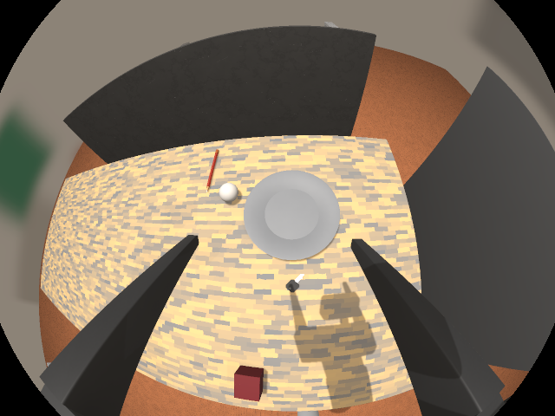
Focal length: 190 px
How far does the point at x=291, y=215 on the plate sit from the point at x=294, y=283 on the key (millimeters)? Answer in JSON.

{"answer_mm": 138}

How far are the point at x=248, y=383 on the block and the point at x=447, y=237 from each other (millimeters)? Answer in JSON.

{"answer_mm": 661}

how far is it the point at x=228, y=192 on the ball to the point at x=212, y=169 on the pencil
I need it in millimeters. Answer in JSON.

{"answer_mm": 114}

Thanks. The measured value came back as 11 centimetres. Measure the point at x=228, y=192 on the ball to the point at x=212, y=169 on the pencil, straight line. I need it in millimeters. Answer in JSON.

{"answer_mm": 110}

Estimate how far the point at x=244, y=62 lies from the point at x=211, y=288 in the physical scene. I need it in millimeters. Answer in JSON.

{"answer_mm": 659}

